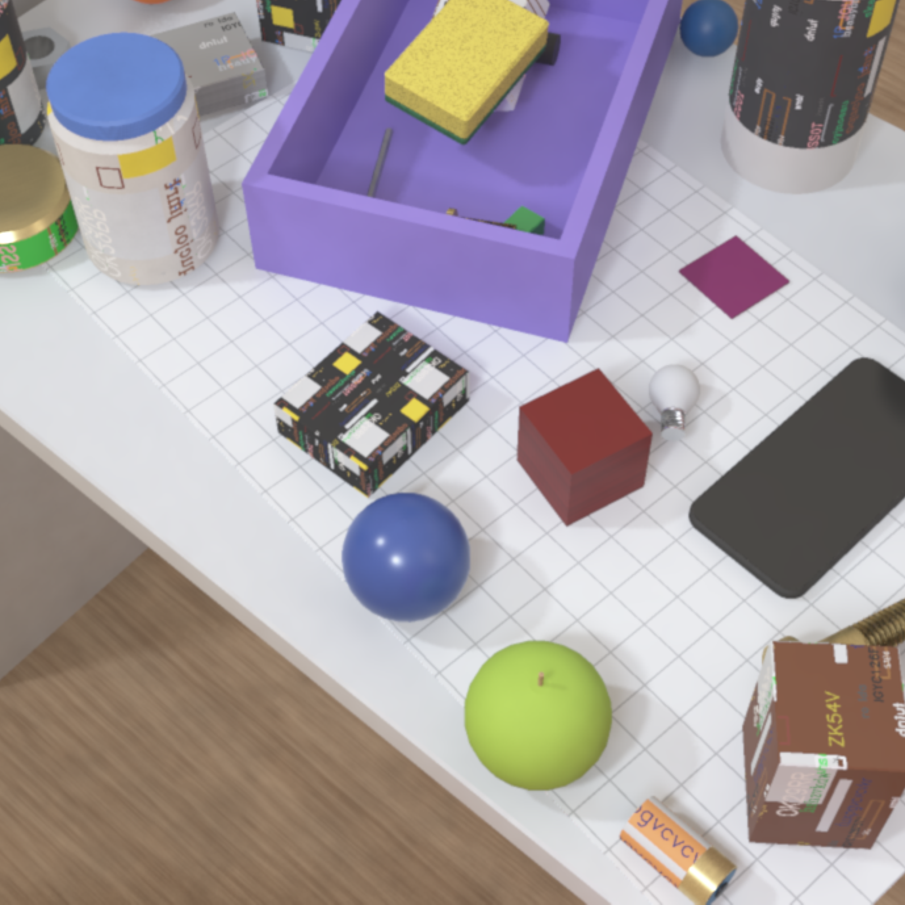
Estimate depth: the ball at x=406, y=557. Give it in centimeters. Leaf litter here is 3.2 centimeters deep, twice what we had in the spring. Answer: 77.4 centimeters
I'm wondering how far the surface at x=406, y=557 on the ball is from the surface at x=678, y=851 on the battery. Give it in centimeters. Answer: 18.8 centimeters
